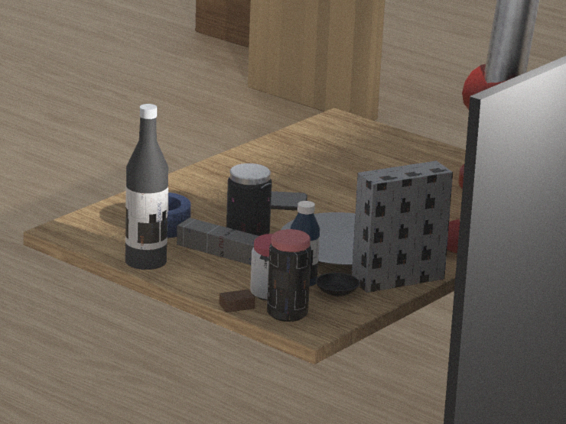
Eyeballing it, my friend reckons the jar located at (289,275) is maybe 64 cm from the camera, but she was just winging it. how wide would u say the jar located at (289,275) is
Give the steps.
Distance ≈ 367.5 cm
Edge pixels: (269, 274), (309, 276)
Apparent size = sqrt((309 - 269)^2 + (276 - 274)^2) = 40 px
Focal length ≈ 2140 px
Actual size = distance * apparent size / focal length = 367.5 * 40 / 2140 = 6.9 cm
